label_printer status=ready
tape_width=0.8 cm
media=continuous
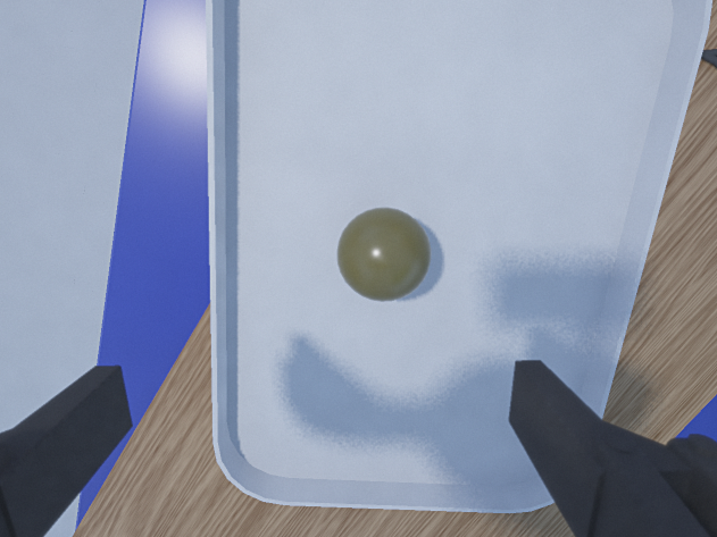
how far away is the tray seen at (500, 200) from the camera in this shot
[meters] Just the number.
0.204
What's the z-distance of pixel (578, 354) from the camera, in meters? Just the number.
0.228
